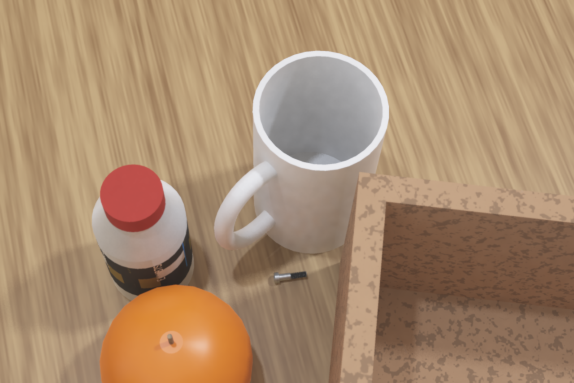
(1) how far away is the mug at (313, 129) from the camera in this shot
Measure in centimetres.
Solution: 56.4 centimeters
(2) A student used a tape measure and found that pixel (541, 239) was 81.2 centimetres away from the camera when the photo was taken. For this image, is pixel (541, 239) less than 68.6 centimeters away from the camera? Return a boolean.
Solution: false
